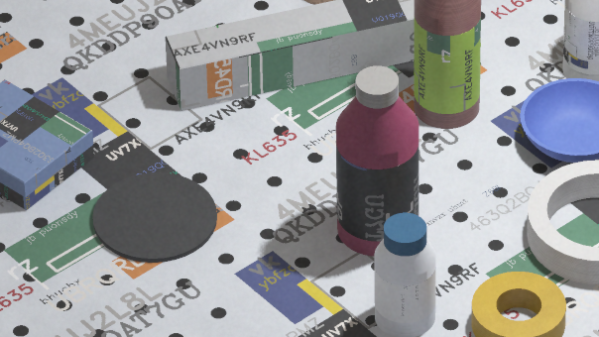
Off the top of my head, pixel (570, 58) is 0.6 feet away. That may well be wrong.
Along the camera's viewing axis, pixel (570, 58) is 11.3 feet out.
